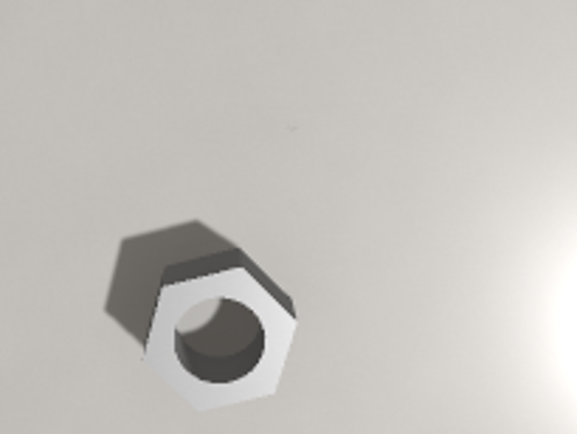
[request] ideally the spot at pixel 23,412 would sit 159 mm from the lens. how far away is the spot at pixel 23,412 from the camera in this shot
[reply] 205 mm.
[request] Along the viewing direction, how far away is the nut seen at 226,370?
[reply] 198 mm.
